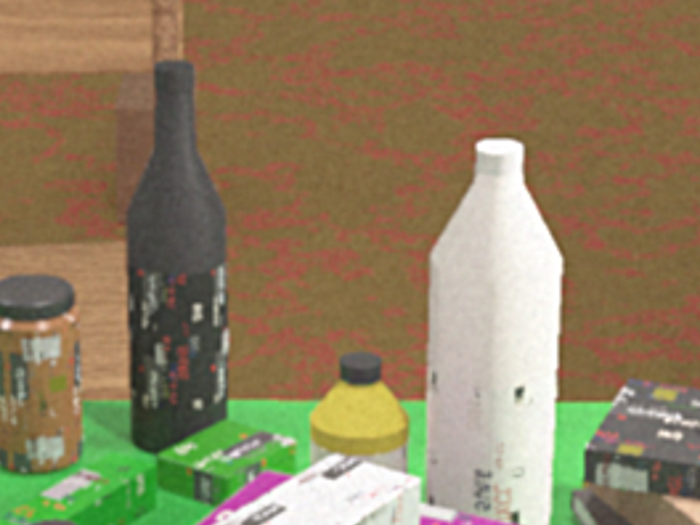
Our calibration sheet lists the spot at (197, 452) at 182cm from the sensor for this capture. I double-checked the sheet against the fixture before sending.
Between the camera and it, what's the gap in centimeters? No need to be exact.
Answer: 182cm
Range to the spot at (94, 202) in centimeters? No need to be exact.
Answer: 423cm
